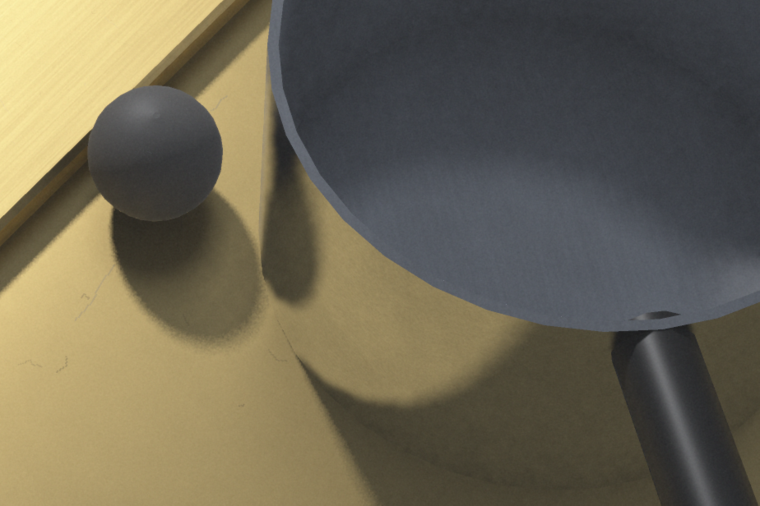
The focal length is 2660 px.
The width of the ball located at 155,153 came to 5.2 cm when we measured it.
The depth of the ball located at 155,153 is 101.9 cm.
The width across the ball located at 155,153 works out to 5.2 cm.
